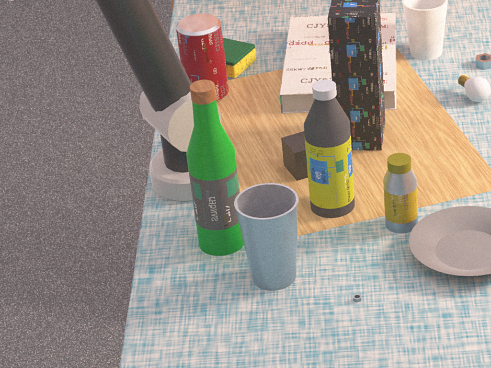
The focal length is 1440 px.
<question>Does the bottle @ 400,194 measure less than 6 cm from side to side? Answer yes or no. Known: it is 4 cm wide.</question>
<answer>Yes</answer>
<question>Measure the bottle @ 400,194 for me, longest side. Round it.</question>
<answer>10 cm</answer>
